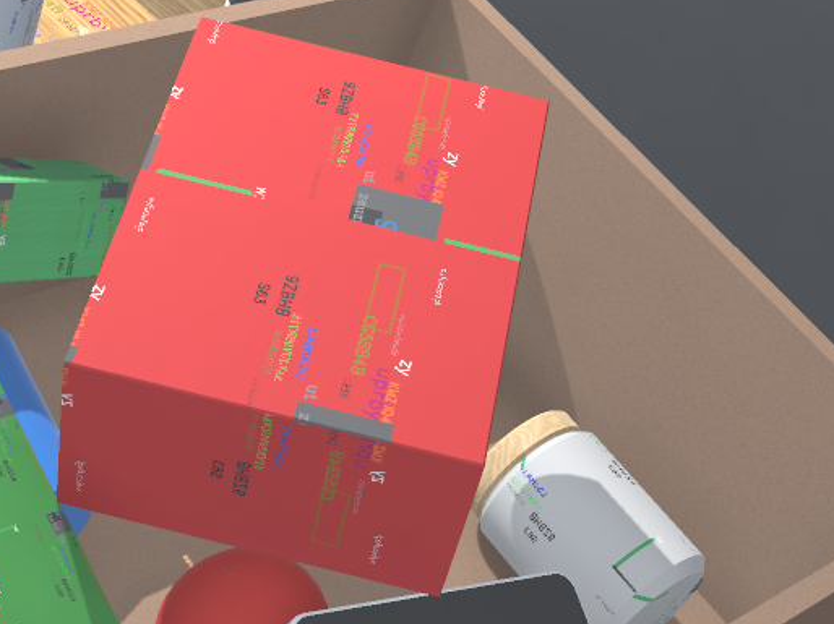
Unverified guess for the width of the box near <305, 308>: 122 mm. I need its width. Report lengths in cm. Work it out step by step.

Depth ≈ 69.8 cm
Edges: (107, 254), (504, 351)
Span in the image = √((504 − 107)² + (351 − 254)²) = 409 px
Focal length ≈ 1810 px
True span = depth × span in the image ÷ focal length = 69.8 × 409 ÷ 1810 = 15.8 cm
